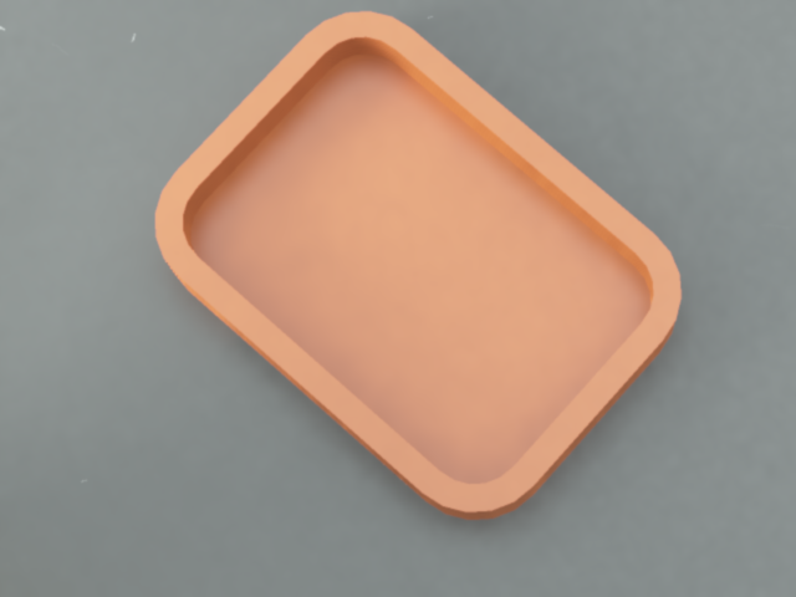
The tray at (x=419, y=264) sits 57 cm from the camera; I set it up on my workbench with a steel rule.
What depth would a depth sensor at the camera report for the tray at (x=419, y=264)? 57 cm.
